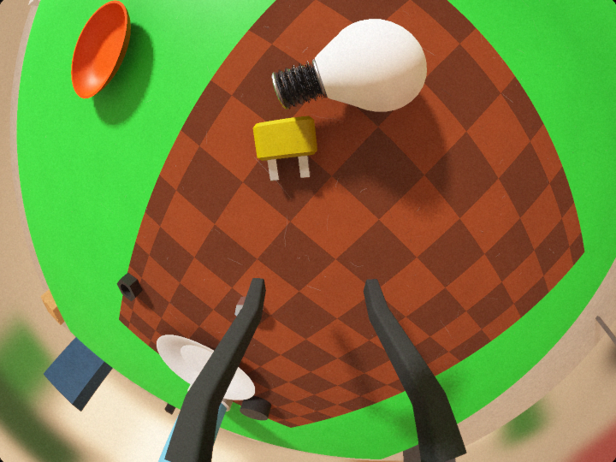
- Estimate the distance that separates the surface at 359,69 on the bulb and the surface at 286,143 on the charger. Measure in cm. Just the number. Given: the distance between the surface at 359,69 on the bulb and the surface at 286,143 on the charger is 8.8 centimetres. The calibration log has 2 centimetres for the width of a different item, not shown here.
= 8.8
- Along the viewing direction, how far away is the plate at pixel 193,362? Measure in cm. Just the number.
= 39.9
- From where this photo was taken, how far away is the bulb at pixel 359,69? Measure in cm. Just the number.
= 12.1
